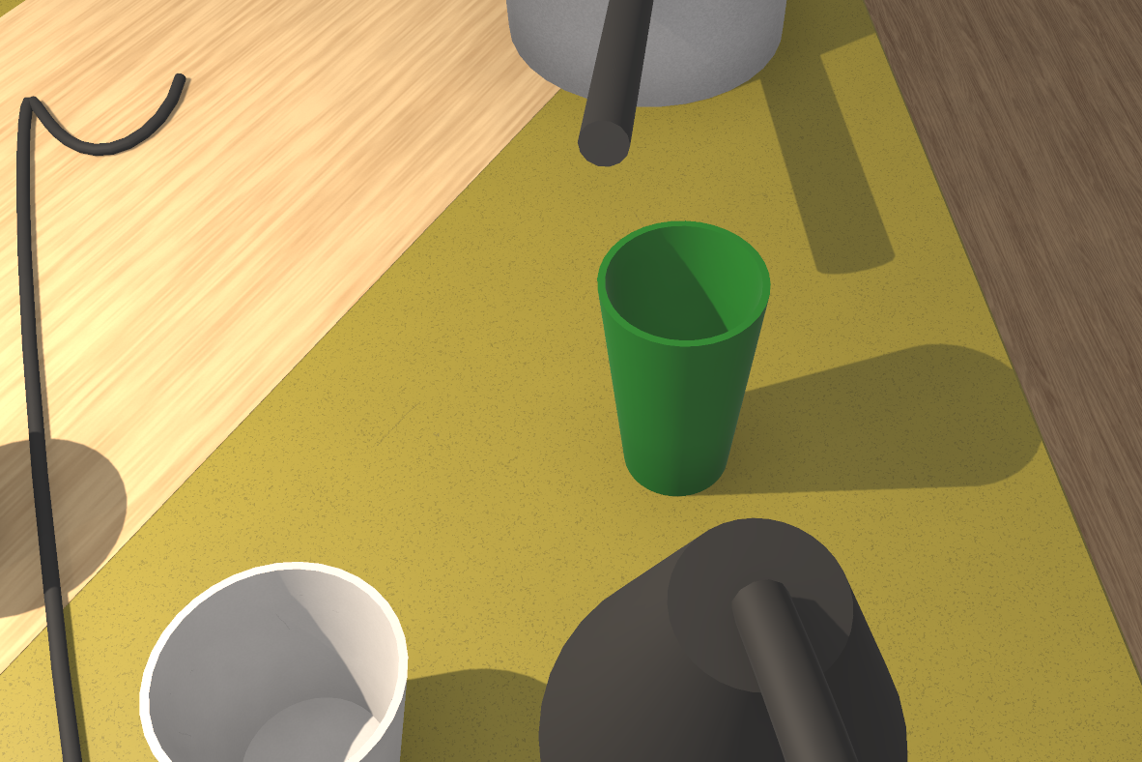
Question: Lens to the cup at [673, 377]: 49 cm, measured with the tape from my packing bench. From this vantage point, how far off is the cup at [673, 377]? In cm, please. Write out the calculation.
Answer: Distance from the camera = 49.0 cm, as given
No estimate is needed, so the answer is 49.0 cm.
